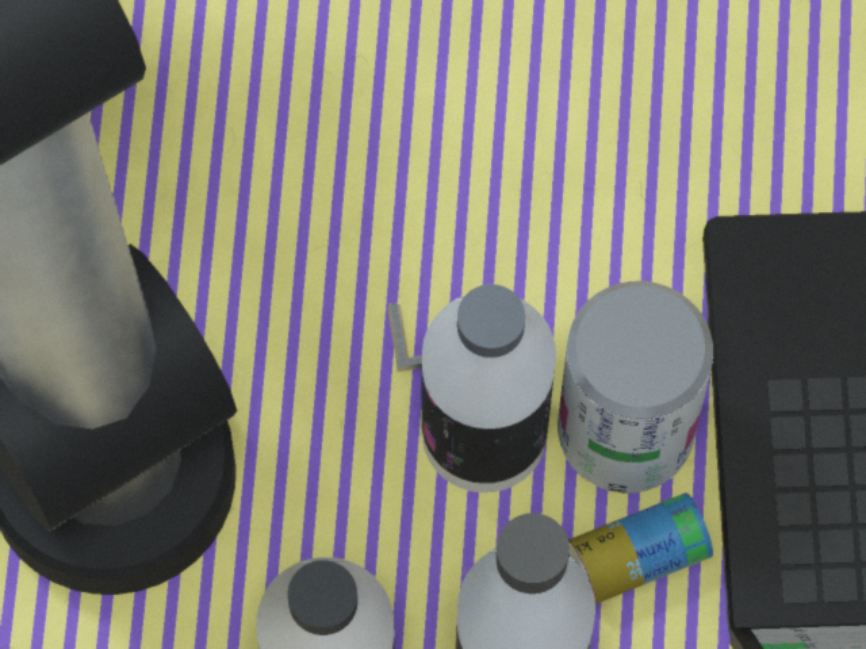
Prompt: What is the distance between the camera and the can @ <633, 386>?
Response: 166 cm

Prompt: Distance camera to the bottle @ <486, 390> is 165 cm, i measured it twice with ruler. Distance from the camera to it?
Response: 165 cm

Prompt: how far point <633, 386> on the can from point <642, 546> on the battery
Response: 10 cm

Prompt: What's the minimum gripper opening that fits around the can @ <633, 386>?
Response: 6 cm

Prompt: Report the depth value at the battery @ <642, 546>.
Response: 173 cm

